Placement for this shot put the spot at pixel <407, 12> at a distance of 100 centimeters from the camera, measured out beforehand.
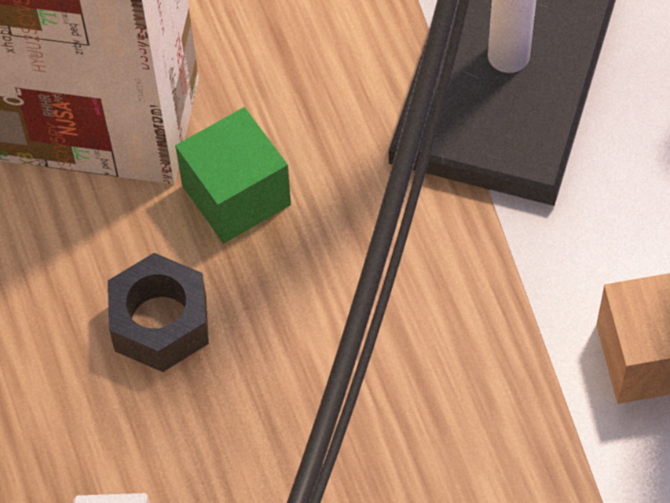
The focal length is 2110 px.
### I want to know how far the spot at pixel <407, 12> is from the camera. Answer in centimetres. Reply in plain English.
The distance from the camera to the spot at pixel <407, 12> is 100 centimeters.

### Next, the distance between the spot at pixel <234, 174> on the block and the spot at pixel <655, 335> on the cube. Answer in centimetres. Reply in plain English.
Between the spot at pixel <234, 174> on the block and the spot at pixel <655, 335> on the cube, the distance is 19.4 centimeters.

